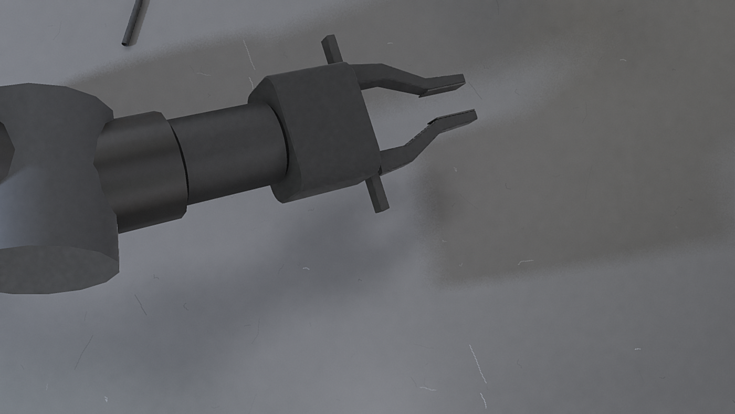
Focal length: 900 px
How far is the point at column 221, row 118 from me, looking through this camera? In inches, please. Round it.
20 inches.
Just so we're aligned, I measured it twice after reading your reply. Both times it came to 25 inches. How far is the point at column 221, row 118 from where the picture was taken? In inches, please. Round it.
25 inches.
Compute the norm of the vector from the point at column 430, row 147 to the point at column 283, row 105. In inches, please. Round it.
9 inches.
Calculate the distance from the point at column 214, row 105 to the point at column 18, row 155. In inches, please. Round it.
13 inches.
